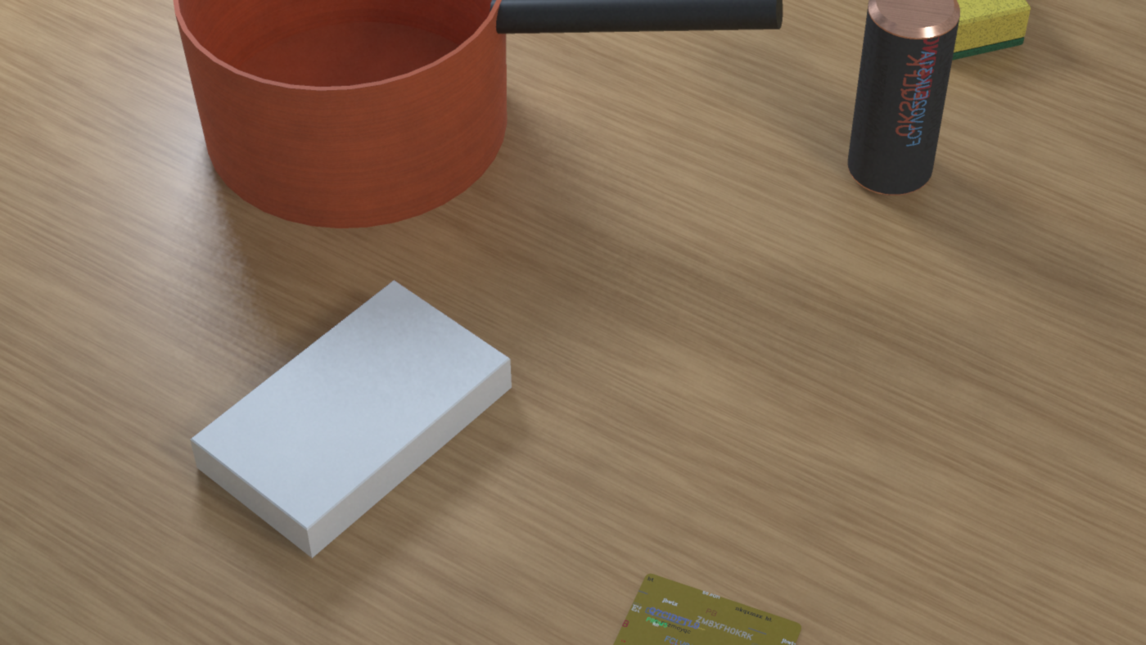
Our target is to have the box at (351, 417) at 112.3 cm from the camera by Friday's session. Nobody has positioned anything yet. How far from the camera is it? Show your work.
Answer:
True span ≈ 15.9 cm
Opposite edges: (244, 504), (456, 323)
Apparent span = √((456 − 244)² + (504 − 323)²) = 279 px
Focal length ≈ 1990 px
Depth = focal length × true span / apparent span = 1990 × 15.9 / 279 = 113.4 cm
